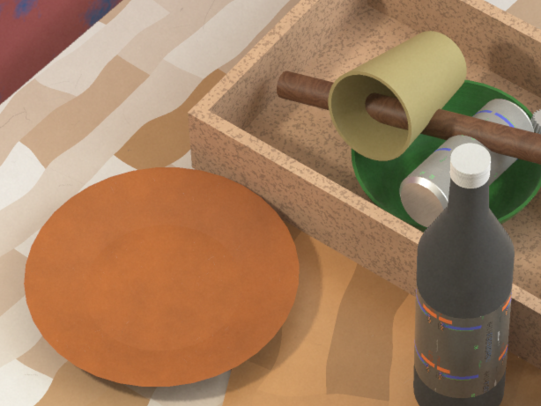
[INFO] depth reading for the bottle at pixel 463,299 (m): 2.1
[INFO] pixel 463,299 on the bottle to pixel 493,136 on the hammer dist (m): 0.24
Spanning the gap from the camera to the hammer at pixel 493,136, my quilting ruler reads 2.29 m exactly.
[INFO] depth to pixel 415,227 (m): 2.3
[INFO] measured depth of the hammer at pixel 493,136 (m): 2.29
